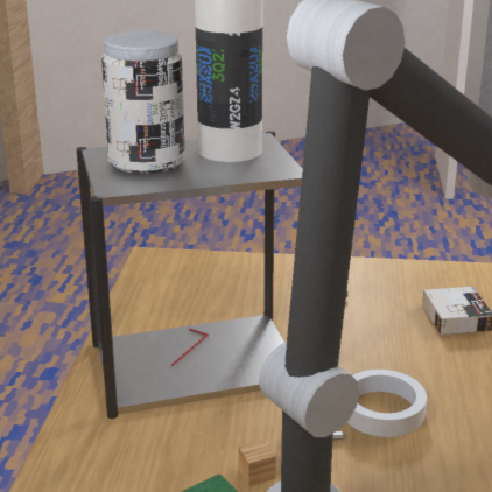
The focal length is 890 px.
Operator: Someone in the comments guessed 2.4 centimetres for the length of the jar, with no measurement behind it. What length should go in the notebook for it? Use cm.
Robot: 15.4 cm
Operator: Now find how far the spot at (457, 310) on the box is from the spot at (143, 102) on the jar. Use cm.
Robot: 53.6 cm
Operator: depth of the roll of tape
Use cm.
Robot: 100.5 cm
